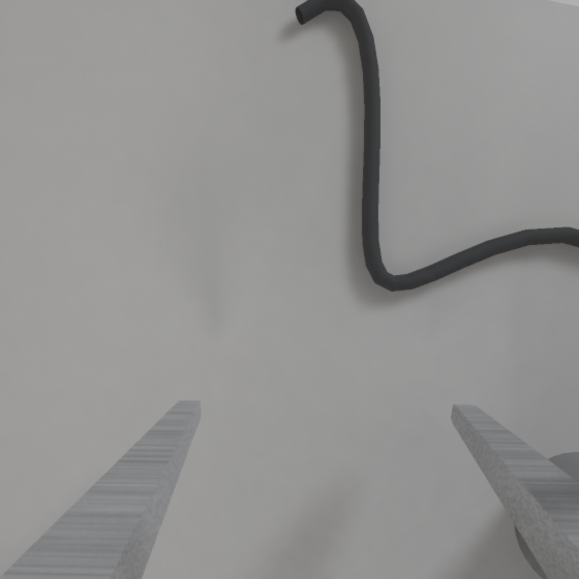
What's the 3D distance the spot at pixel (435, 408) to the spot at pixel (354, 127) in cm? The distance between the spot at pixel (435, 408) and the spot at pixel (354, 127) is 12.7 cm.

12.7 cm

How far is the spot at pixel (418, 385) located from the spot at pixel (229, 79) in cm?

15.9 cm

